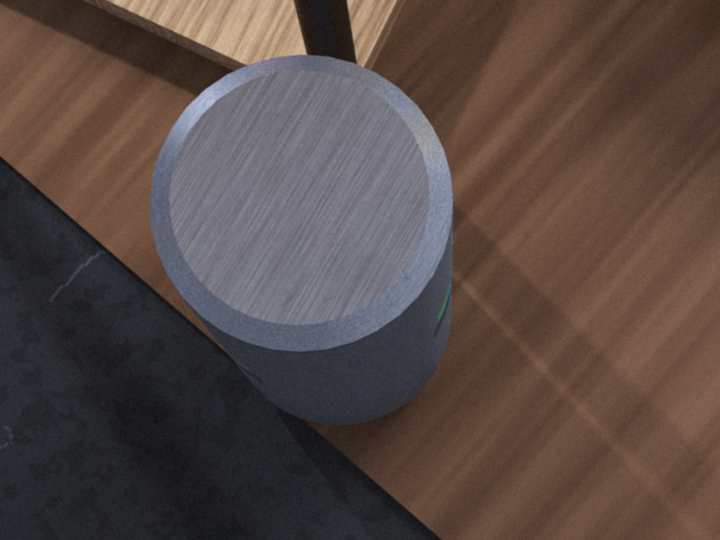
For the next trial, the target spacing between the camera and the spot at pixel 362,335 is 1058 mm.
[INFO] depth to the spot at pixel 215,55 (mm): 465
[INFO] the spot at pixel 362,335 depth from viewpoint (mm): 327
